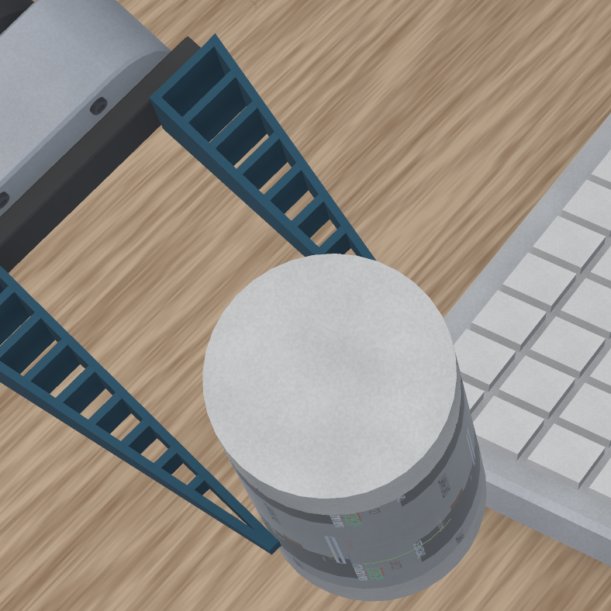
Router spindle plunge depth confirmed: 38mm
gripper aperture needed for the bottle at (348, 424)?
53mm
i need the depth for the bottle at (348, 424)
704mm
